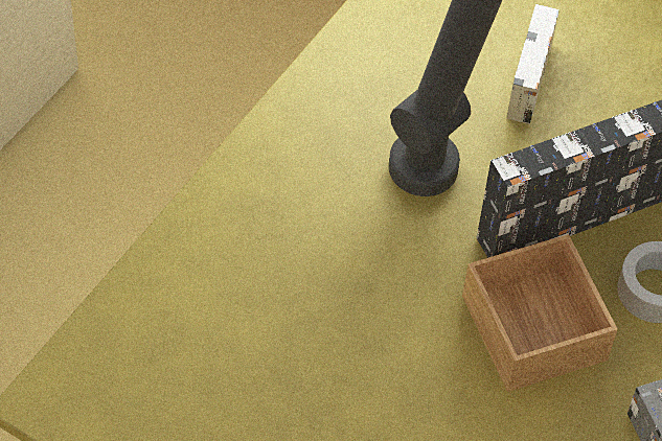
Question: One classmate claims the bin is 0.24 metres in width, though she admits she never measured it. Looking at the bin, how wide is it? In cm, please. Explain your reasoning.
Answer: Depth ~ 271.2 cm
Edge pixels: (479, 331), (598, 292)
Span in the image = sqrt((598 - 479)**2 + (331 - 292)**2) = 125 px
Focal length ~ 1910 px
Actual span = depth * span in the image / focal length = 271.2 * 125 / 1910 = 17.7 cm
